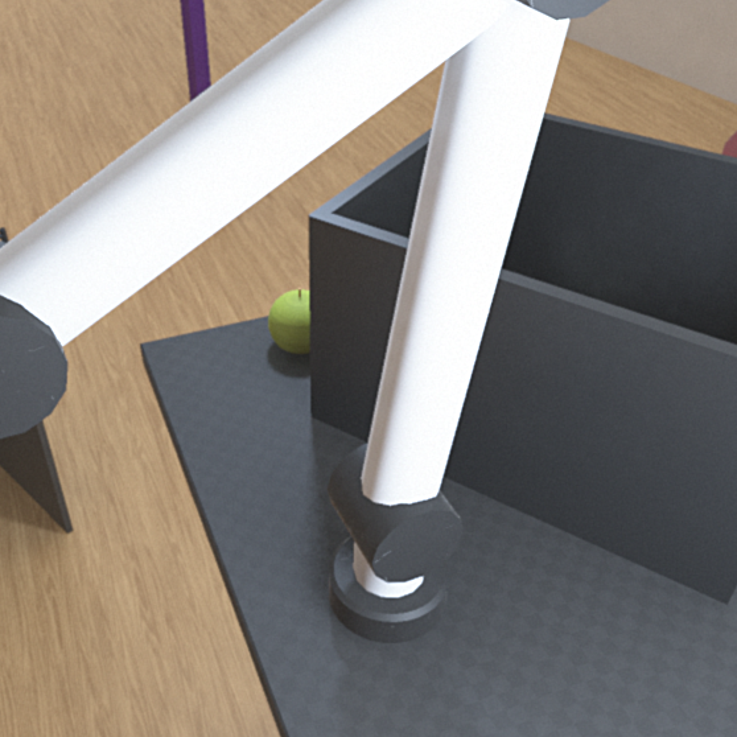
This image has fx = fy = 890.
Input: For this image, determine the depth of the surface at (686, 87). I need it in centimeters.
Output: about 365.5 centimetres
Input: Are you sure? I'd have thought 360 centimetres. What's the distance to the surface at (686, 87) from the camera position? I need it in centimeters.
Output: about 365.5 centimetres
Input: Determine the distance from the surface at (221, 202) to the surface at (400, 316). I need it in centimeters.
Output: about 15.8 centimetres
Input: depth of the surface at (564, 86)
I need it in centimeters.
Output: about 365 centimetres
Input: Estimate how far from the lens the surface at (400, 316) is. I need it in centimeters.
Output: about 53.8 centimetres
